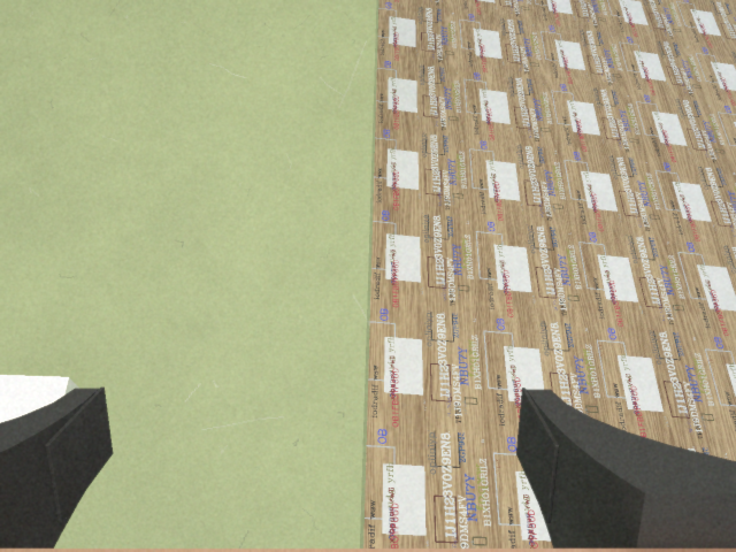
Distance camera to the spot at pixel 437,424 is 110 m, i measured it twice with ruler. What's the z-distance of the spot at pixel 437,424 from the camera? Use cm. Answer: It looks closer to 107.7cm, so I'd double-check that 110 m.
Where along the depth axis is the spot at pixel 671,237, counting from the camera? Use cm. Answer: 137.9cm
